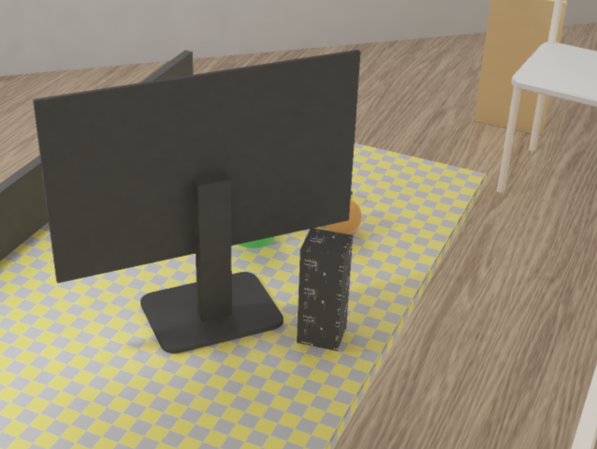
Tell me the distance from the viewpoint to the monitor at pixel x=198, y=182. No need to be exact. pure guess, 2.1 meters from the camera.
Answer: 1.6 meters, roughly.
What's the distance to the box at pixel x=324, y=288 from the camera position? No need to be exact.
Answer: I'd estimate 1.6 meters.
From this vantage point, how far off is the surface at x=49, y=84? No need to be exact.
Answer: Depth: 4.5 meters.
